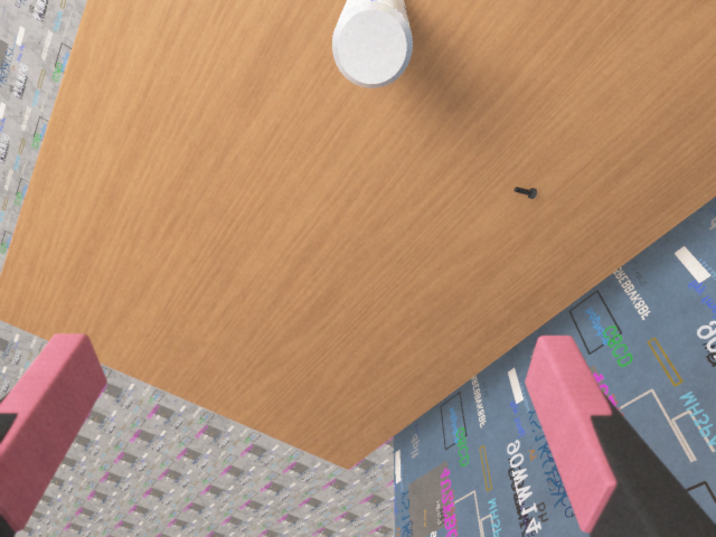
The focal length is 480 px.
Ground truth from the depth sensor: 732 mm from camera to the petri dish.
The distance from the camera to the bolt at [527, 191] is 506 mm.
